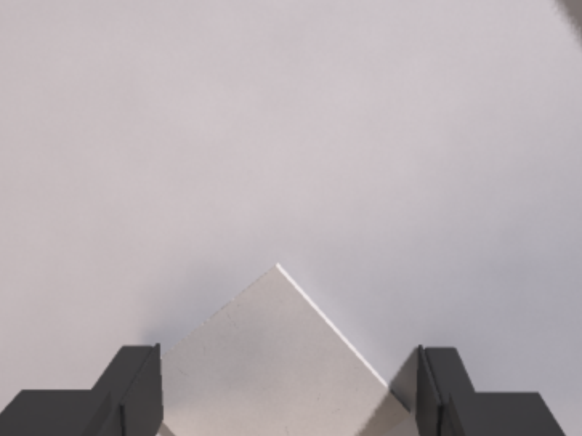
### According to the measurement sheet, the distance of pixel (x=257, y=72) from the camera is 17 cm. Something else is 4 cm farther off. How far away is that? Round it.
21 cm

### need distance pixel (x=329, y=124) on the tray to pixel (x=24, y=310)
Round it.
11 cm

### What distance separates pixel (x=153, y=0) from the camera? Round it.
17 cm

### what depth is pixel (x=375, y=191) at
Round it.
18 cm

